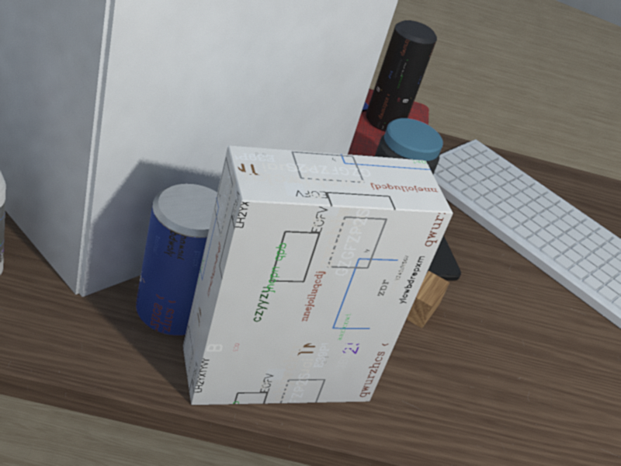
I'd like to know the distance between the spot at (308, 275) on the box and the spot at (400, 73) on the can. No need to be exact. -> about 49 cm
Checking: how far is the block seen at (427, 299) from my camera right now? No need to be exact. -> about 83 cm
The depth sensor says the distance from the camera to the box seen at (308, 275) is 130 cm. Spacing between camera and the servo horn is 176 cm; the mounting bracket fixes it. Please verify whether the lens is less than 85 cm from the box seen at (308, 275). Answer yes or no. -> no
